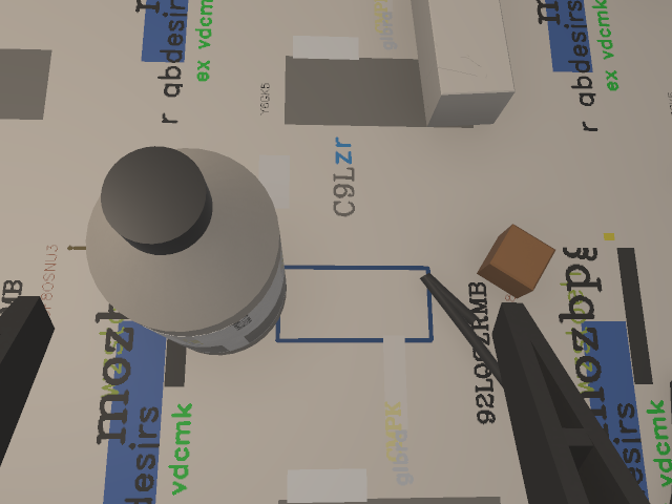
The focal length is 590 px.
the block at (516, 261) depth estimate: 29.6 centimetres
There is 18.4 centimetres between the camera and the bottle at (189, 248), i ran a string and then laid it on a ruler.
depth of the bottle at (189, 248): 18.4 centimetres
